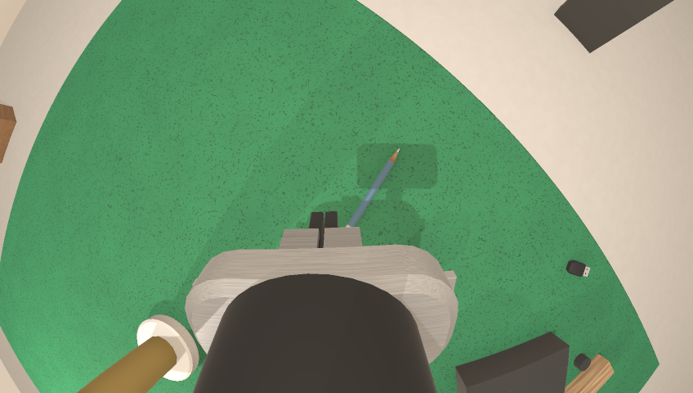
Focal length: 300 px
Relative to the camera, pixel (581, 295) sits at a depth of 28.2 cm.
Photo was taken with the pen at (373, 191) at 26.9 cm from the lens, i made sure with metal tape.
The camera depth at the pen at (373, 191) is 26.9 cm.
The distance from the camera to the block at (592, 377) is 24.2 cm.
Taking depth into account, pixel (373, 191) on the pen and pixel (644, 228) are 185.4 cm apart.
